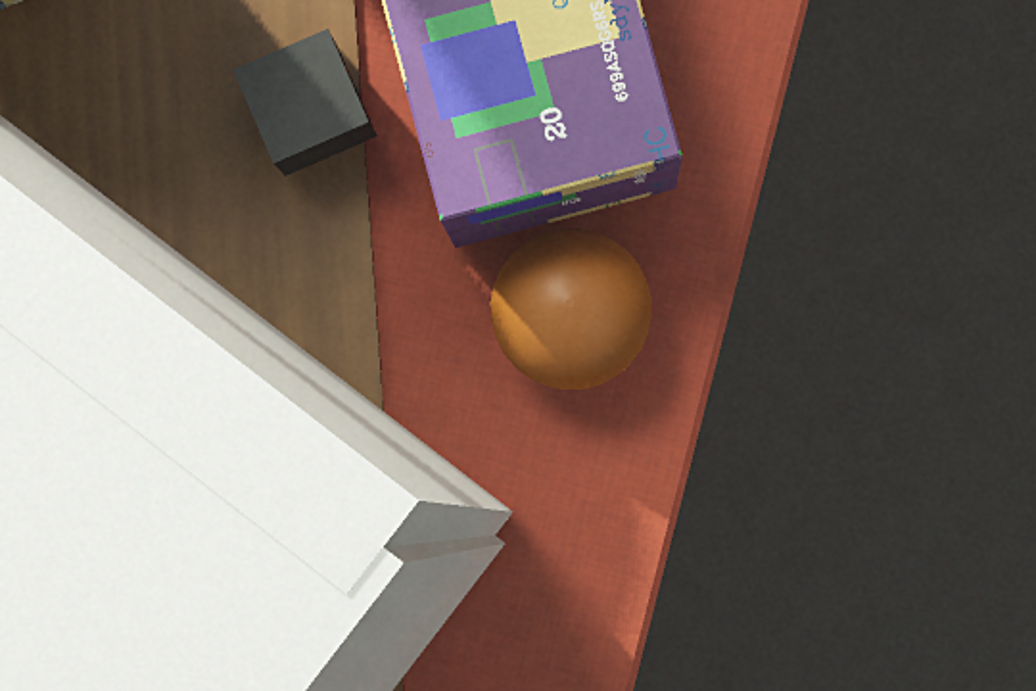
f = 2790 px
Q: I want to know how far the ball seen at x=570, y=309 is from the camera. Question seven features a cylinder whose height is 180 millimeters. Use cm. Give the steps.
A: Physical size ≈ 4.2 cm
Edges: (492, 309), (651, 309)
Size in the image = 651 - 492 = 159 px
Depth = focal length × physical size / size in the image = 2790 × 4.2 / 159 = 73.7 cm
